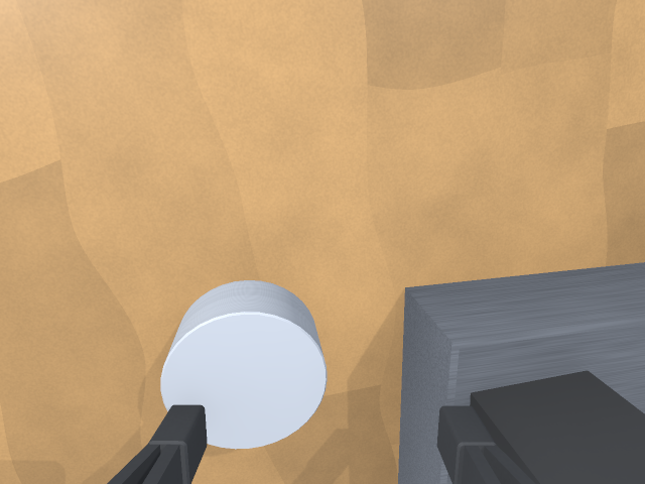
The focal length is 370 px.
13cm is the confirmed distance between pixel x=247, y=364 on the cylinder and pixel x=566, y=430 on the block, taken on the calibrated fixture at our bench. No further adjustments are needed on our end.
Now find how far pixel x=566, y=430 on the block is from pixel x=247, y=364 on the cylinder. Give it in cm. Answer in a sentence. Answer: A straight line from pixel x=247, y=364 on the cylinder to pixel x=566, y=430 on the block would be 13cm long.
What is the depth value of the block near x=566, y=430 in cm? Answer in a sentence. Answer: Measured from the camera, the block near x=566, y=430 is 14.9cm away.
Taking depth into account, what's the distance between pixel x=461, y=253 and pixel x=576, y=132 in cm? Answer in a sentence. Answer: The vector from pixel x=461, y=253 to pixel x=576, y=132 has a length of 6.4cm.
